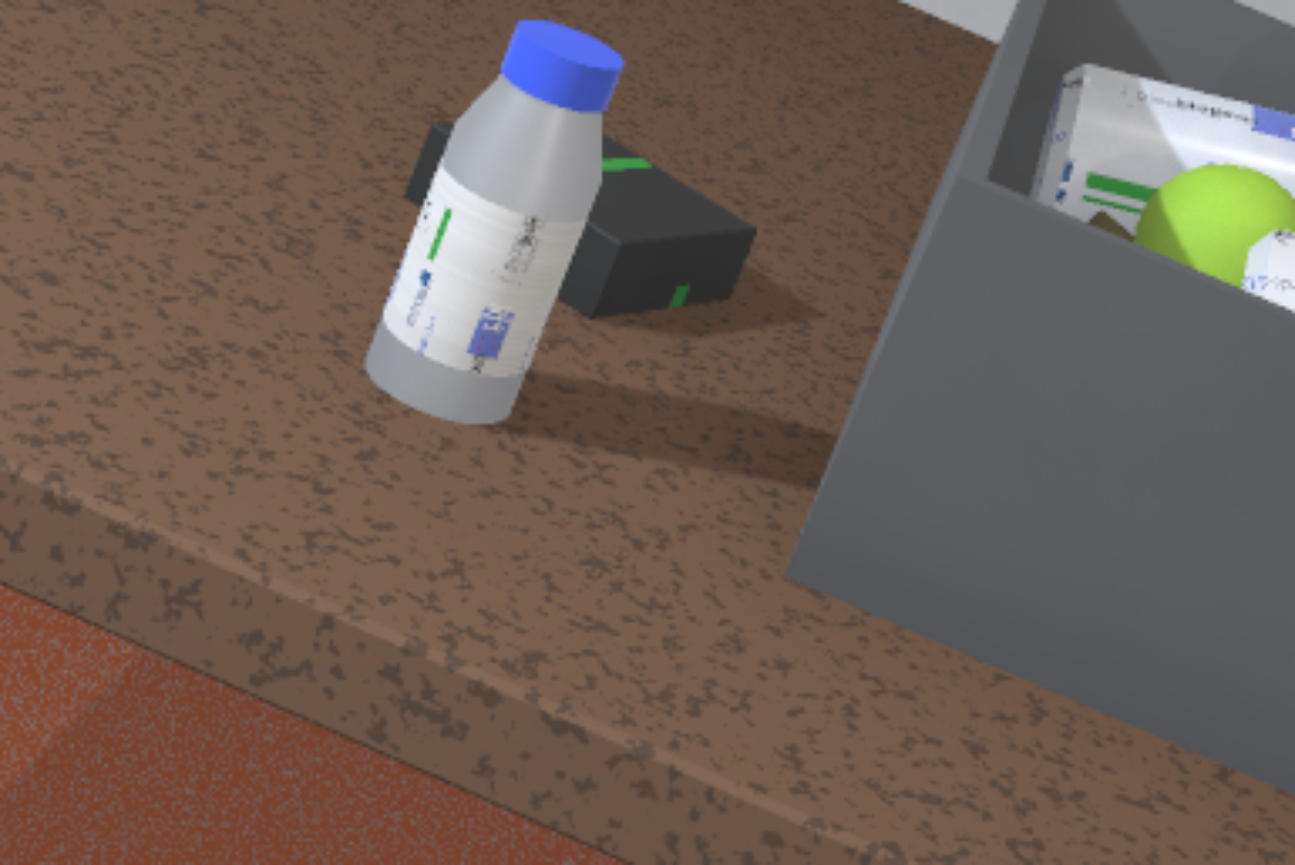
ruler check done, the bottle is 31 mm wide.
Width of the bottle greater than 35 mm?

No

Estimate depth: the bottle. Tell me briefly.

The bottle sits 599 mm from the camera.

